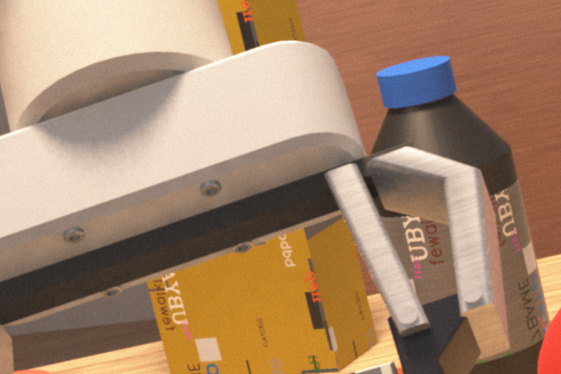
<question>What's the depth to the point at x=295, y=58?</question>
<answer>54.9 centimetres</answer>
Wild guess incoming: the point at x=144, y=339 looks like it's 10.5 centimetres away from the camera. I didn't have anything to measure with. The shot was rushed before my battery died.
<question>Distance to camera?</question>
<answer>442.2 centimetres</answer>
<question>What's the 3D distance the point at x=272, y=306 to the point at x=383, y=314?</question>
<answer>8.7 centimetres</answer>
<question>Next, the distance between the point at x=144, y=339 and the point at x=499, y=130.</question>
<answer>245 centimetres</answer>
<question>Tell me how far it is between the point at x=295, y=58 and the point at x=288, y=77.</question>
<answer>0.6 centimetres</answer>
